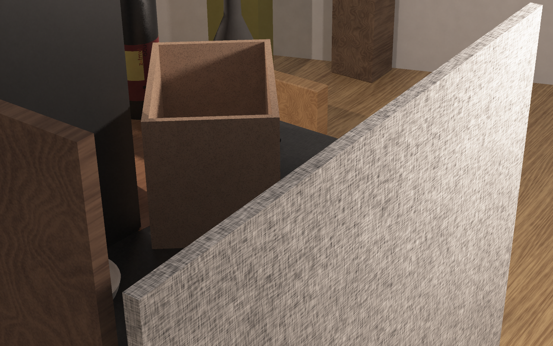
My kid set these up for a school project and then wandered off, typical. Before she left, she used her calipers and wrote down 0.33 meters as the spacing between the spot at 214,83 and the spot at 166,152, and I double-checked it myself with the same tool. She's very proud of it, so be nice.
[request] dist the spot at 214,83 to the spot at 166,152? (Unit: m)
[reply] 0.33 meters
